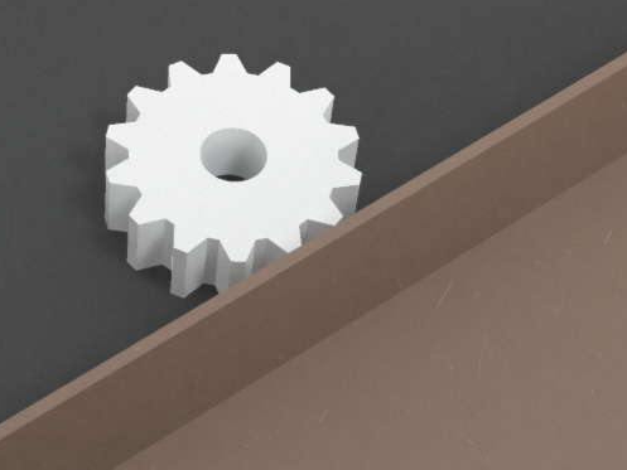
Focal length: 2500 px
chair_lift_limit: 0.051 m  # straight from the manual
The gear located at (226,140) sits 0.401 m from the camera.
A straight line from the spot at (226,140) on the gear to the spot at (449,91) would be 0.044 m long.
